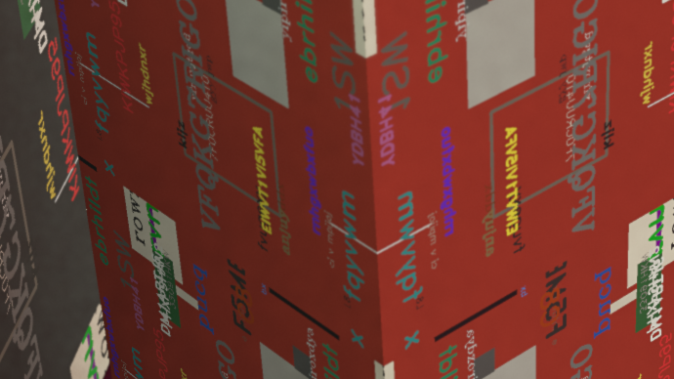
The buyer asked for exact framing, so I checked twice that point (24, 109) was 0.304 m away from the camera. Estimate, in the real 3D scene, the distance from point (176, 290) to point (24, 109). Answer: Straight line: 0.075 m.
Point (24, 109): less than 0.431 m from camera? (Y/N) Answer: Y
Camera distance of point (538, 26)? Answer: The camera is 0.201 m from point (538, 26).
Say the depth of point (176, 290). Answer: The camera is 0.239 m from point (176, 290).
